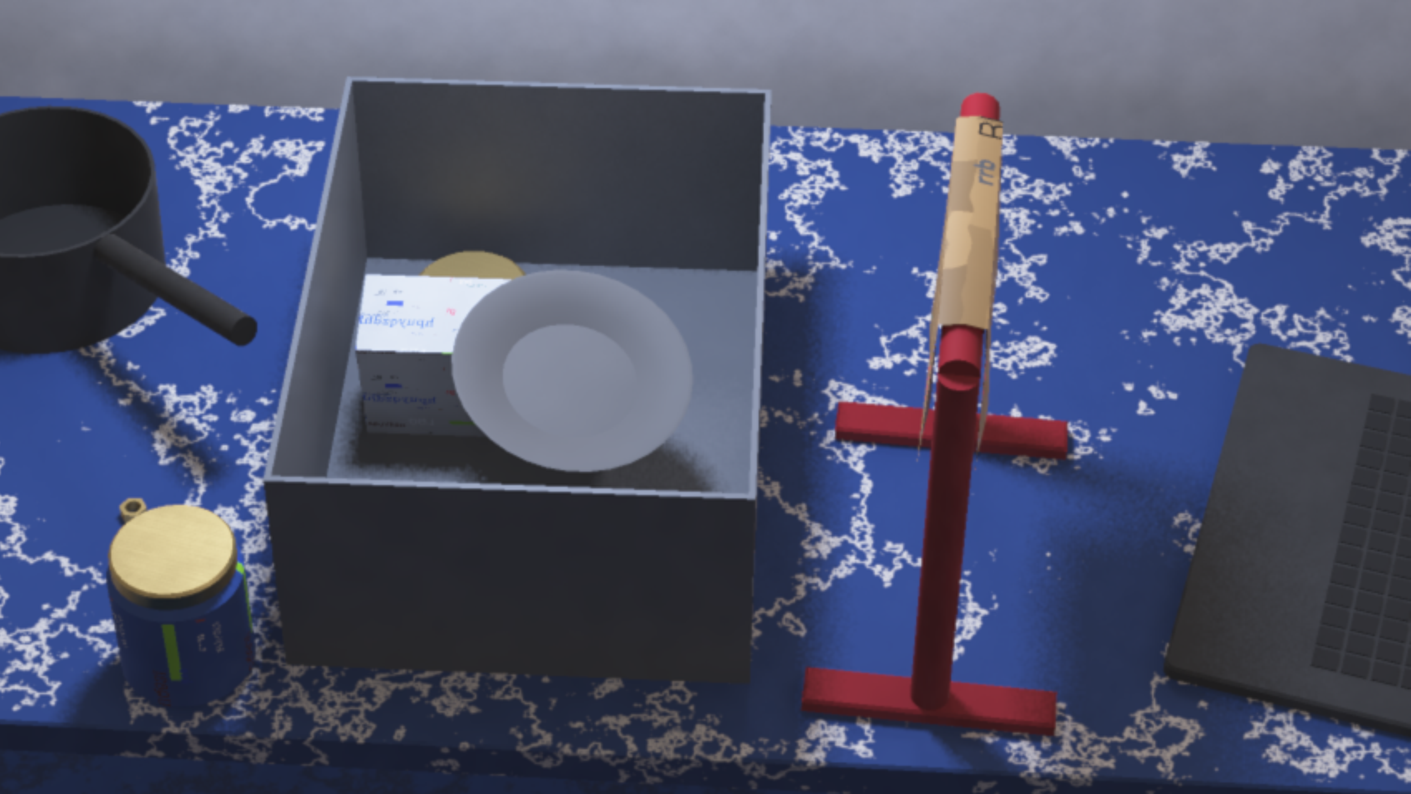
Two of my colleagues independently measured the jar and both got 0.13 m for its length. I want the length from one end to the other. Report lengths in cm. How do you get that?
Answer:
Physical span ≈ 13.0 cm (given)
Answer: 13.0 cm
